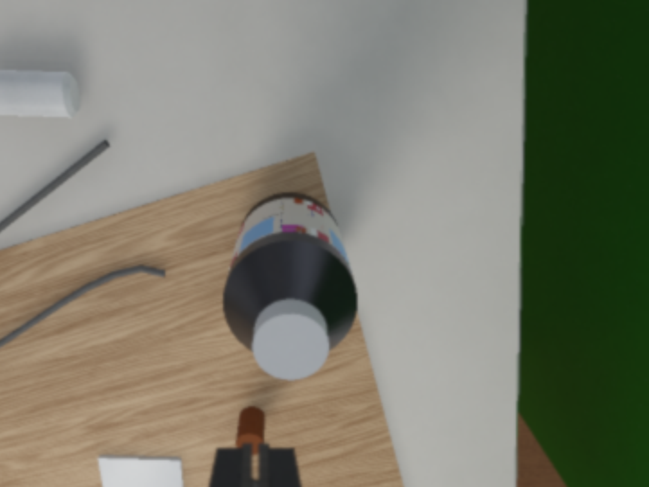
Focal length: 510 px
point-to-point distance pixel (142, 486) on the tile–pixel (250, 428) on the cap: 4.6 in
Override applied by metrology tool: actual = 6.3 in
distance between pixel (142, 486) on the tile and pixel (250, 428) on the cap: 6.3 in
